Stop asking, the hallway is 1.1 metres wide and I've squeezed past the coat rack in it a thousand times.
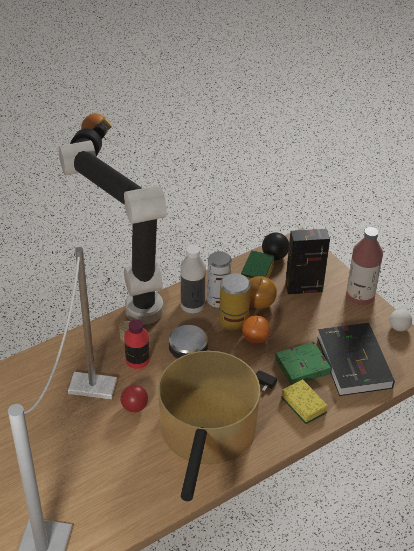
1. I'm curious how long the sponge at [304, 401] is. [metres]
0.09 metres
